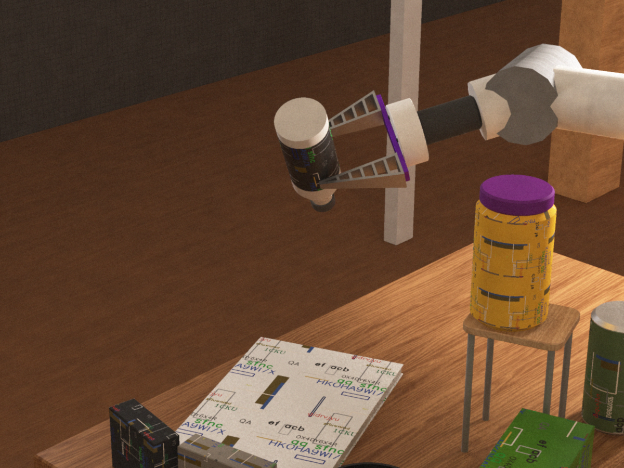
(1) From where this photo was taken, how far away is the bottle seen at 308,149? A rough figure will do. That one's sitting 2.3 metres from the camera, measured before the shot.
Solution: 2.3 metres.
